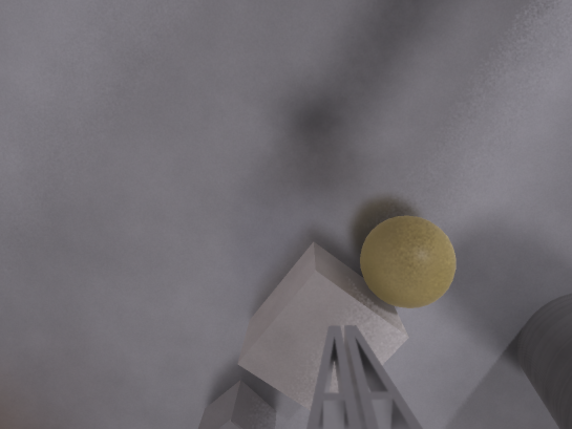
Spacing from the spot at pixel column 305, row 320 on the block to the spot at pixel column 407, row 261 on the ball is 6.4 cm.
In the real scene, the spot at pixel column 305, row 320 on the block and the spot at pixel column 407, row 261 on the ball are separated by 6.4 cm, point to point.
